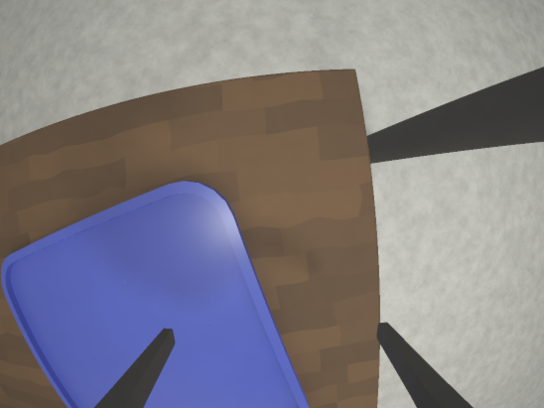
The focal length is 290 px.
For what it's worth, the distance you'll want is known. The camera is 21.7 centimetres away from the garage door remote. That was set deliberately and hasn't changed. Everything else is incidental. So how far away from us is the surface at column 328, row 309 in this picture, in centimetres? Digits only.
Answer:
20.7
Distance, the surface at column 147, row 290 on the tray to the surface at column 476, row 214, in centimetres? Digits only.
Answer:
117.8
